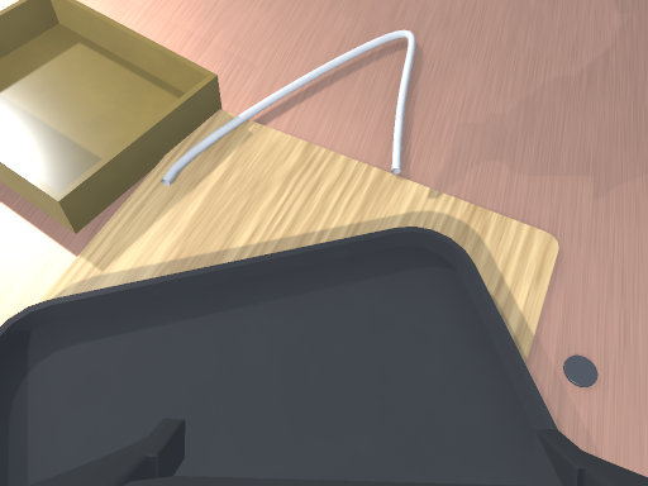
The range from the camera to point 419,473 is 28.1 cm.
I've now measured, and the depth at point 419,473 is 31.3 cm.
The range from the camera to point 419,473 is 31.3 cm.
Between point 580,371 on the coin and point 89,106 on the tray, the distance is 41.1 cm.
